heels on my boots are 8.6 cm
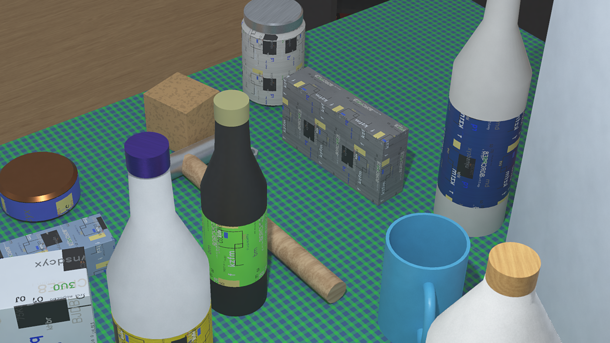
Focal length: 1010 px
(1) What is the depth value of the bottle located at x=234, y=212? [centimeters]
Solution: 88.8 cm.
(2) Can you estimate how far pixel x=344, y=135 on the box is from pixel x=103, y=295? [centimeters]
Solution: 30.8 cm.
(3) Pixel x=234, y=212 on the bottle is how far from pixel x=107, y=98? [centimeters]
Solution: 205.2 cm.
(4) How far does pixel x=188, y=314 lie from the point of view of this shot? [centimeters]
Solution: 74.4 cm.
